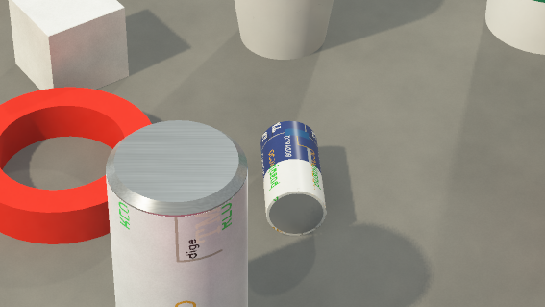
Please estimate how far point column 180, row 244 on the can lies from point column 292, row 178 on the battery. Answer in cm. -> 15 centimeters
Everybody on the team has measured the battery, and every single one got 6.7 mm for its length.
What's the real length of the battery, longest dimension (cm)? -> That 6.7 mm doesn't fit this picture. I'd estimate 6.7 centimeters.
